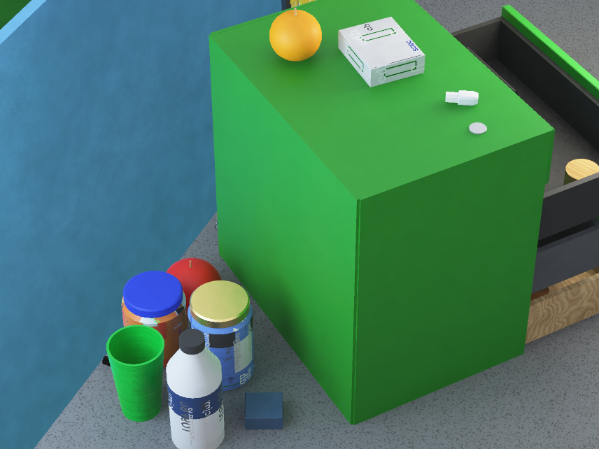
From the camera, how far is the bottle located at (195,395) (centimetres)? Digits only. 193
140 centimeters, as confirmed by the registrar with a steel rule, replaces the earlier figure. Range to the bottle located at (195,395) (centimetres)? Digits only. 140
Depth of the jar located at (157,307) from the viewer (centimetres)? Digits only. 148
